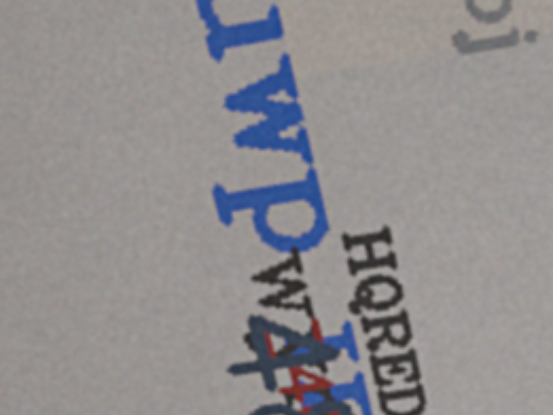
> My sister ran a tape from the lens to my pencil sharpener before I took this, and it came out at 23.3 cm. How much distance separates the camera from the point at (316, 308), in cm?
15
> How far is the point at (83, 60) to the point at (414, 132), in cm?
4
